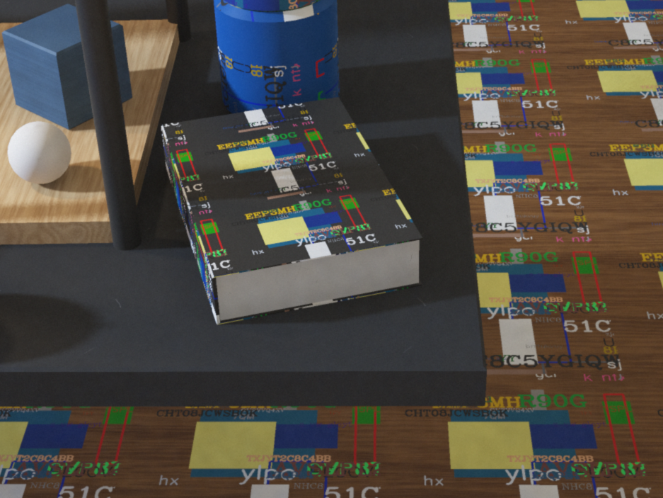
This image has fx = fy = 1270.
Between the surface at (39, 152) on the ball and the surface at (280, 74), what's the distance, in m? about 0.186 metres
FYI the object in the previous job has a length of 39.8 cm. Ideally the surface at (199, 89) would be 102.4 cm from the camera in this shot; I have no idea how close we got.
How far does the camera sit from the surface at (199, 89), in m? about 0.99 metres
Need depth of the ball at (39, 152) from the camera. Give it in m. about 0.823 metres
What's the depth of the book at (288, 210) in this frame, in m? about 0.781 metres
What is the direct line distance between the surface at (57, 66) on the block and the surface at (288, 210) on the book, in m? about 0.216 metres
